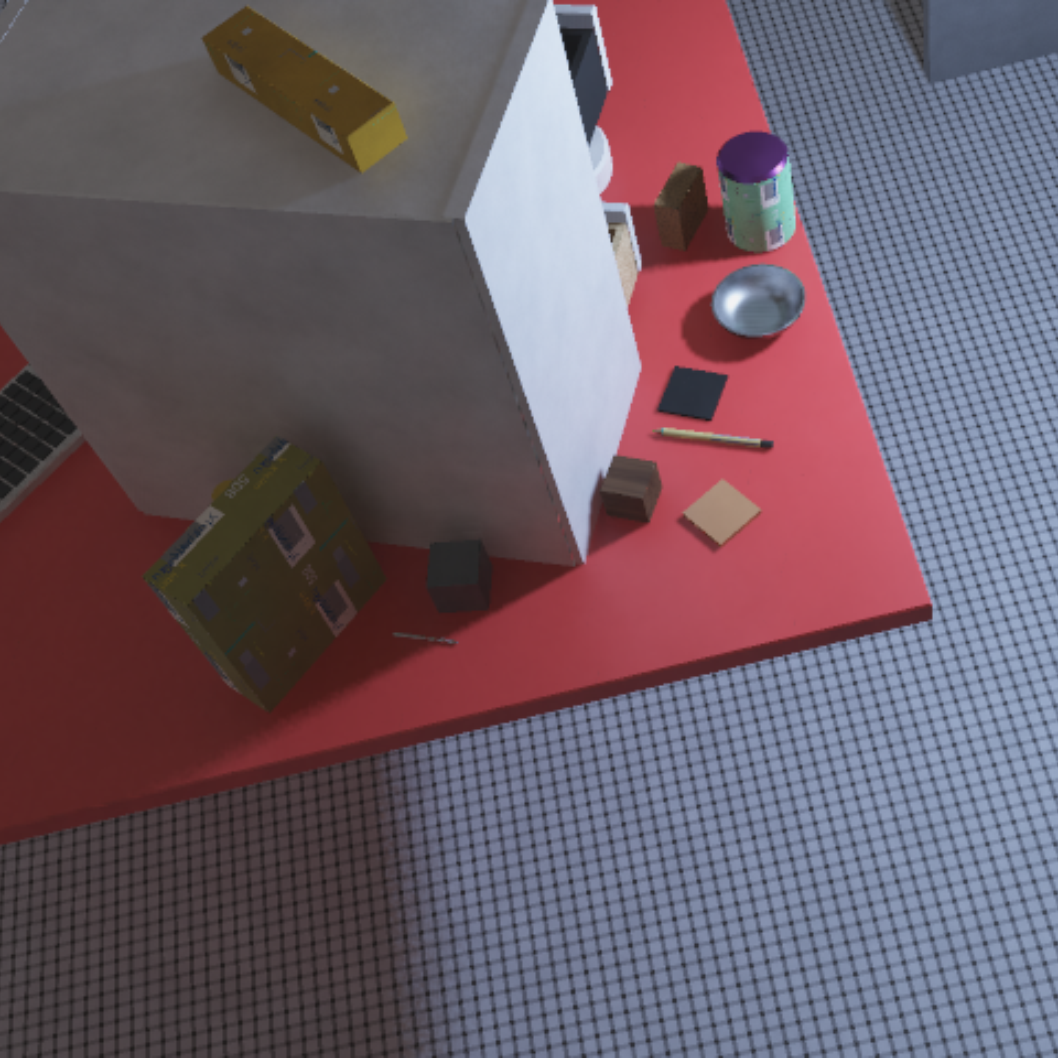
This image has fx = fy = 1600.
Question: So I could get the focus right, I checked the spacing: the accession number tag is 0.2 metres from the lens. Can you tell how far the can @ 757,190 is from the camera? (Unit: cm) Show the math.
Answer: Real span ≈ 7.2 cm
Edge pixels: (720, 196), (790, 188)
Span in pixels = √((790 − 720)² + (196 − 188)²) = 70 px
Distance = focal length × real span ÷ span in pixels = 1600 × 7.2 ÷ 70 = 164.6 cm
